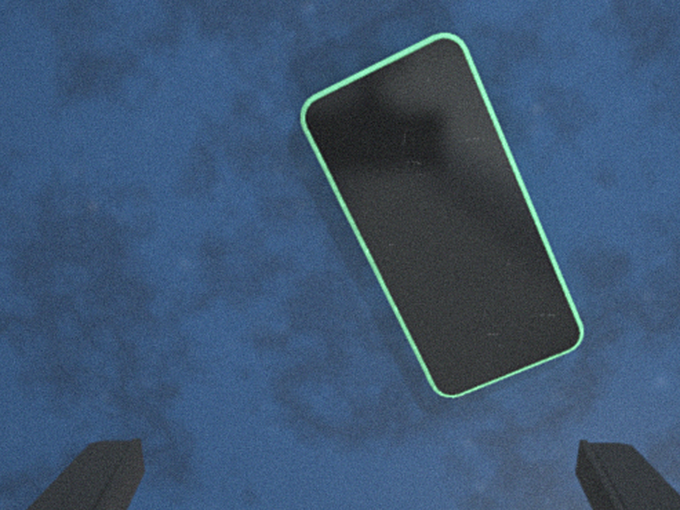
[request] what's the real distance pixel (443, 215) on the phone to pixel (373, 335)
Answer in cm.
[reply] 6.9 centimetres
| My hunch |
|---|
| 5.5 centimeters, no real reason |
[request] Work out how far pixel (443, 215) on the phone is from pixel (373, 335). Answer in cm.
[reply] 6.9 centimetres
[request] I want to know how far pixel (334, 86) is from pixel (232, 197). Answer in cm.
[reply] 6.8 centimetres
